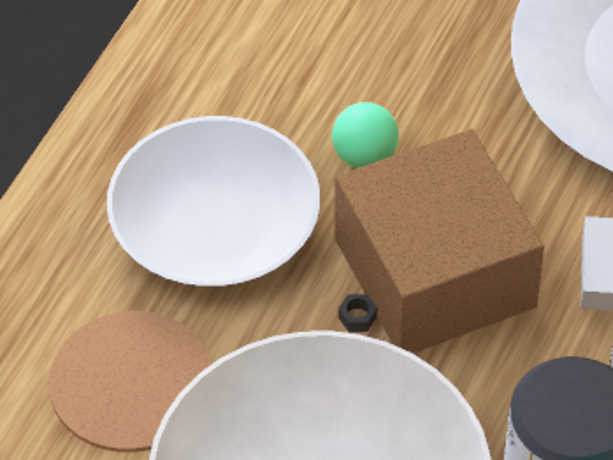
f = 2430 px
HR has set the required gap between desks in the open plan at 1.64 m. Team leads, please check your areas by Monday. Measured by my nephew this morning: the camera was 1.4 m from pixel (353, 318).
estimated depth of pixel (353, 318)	1.4 m.
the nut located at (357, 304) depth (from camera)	1.41 m.
